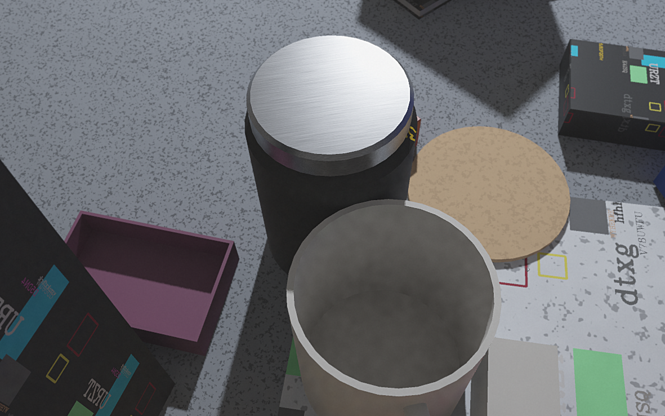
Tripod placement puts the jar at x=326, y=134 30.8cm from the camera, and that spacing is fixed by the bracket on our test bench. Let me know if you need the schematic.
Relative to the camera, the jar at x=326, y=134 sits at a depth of 30.8cm.
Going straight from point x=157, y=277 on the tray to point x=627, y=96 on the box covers 38.2cm.
